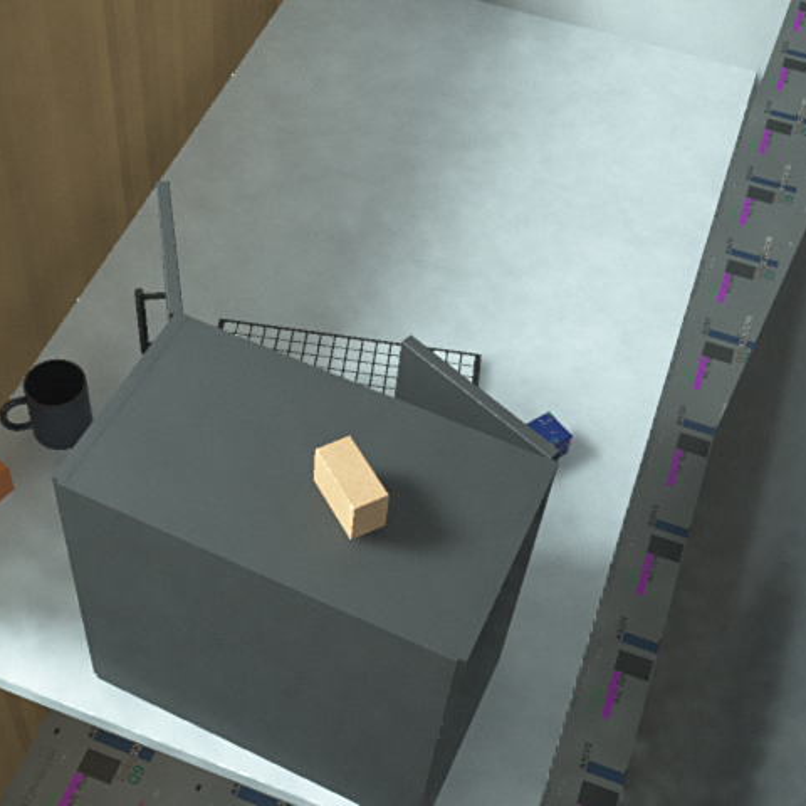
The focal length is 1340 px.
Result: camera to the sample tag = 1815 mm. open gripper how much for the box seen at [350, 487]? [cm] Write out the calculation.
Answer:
Distance from the camera ≈ 115.9 cm
Endpoints: (328, 500), (373, 473)
Apparent size = √((373 − 328)² + (500 − 473)²) = 52 px
True size = distance from the camera × apparent size ÷ focal length = 115.9 × 52 ÷ 1340 = 4.5 cm
